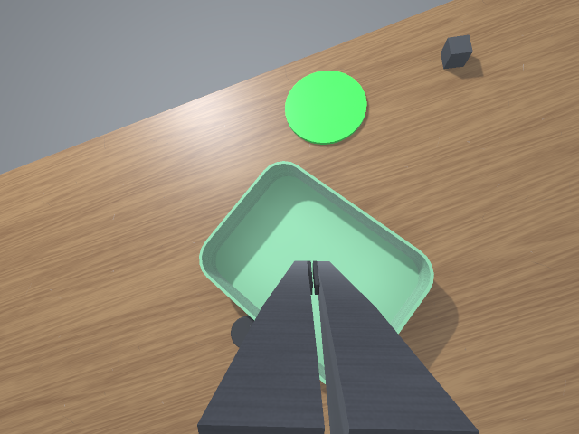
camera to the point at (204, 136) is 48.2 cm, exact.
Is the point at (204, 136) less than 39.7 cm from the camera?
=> No
